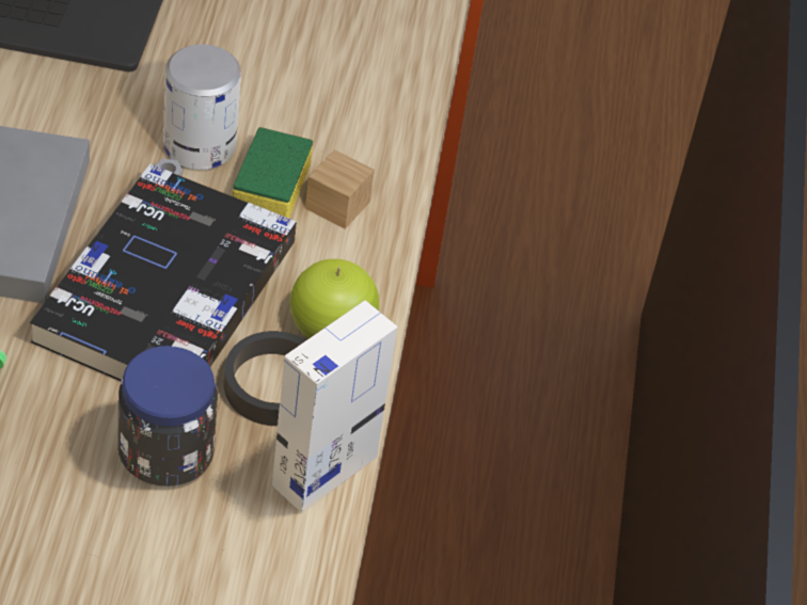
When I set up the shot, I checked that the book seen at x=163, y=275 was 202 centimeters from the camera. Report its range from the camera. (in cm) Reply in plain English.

202 centimeters.

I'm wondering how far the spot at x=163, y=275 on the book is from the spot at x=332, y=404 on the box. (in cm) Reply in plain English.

I get 29 centimeters.

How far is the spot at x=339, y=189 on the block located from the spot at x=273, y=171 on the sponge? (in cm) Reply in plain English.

It comes to 7 centimeters.

